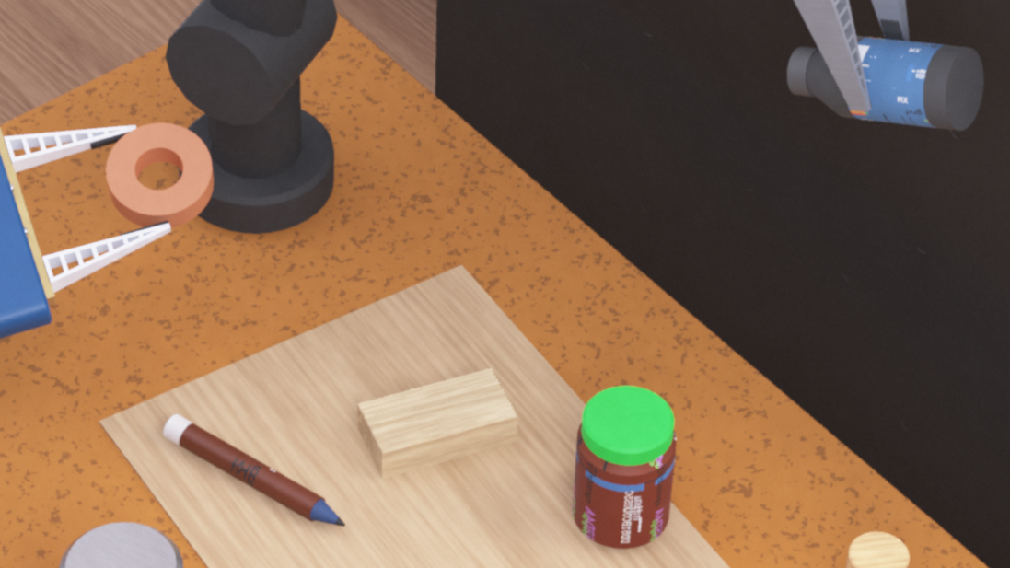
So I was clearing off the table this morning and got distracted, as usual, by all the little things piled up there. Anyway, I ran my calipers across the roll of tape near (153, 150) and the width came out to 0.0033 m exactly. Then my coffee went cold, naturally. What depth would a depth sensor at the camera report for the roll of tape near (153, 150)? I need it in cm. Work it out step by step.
0.0033 m can't be right, so I'll go by the picture.
Real size: about 6.9 cm
Edges: (107, 175), (213, 175)
Size in the image = 213 - 107 = 106 px
Focal length: about 3340 px
Depth = focal length * real size / size in the image = 3340 * 6.9 / 106 = 217.4 cm
